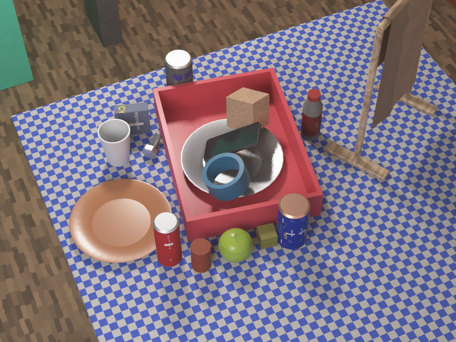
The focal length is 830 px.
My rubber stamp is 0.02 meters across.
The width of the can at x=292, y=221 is 0.06 meters.
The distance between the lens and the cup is 1.93 meters.
